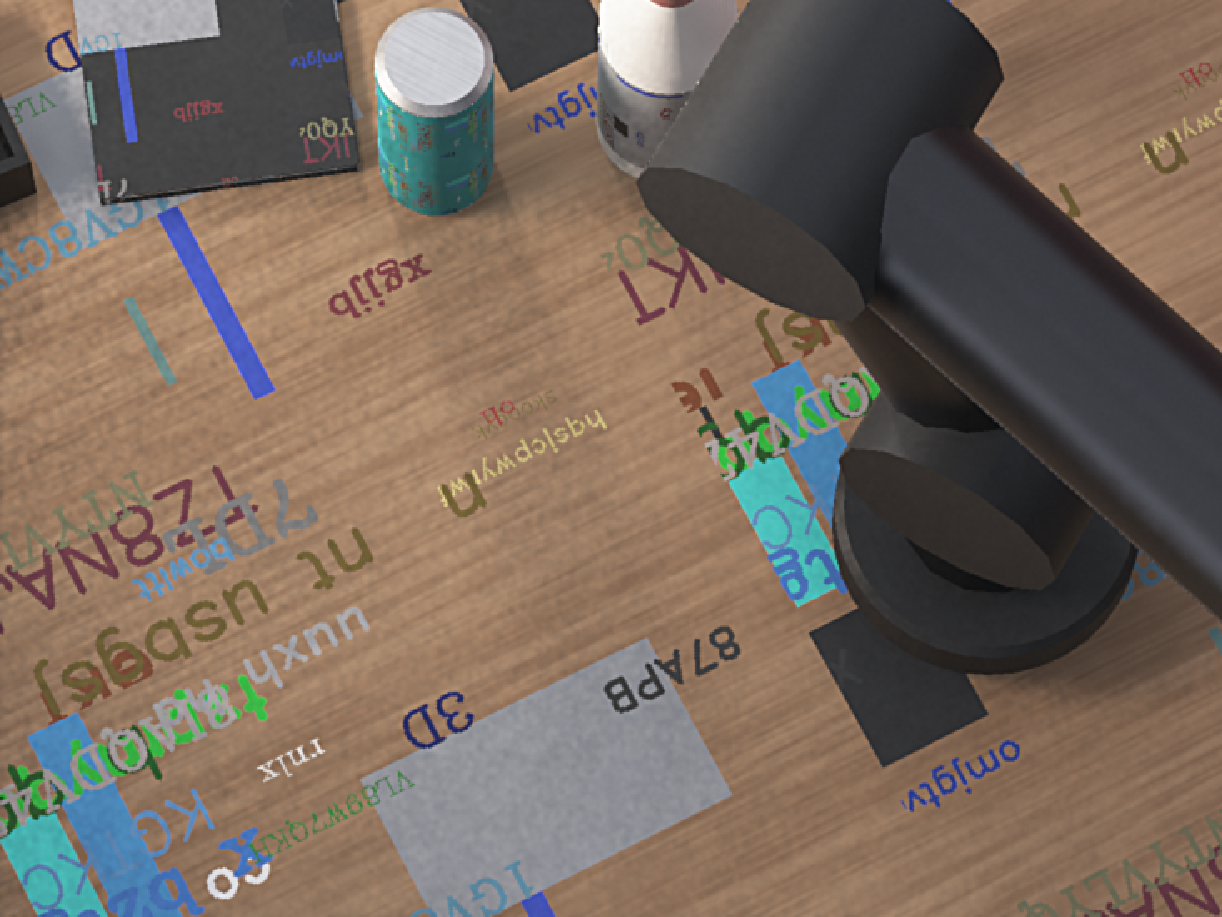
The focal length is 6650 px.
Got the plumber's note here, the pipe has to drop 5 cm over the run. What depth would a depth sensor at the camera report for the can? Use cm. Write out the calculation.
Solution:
True span ~ 5.2 cm
Edges: (377, 111), (492, 111)
Span in the image = 492 - 377 = 115 px
Depth = focal length * true span / span in the image = 6650 * 5.2 / 115 = 300.7 cm
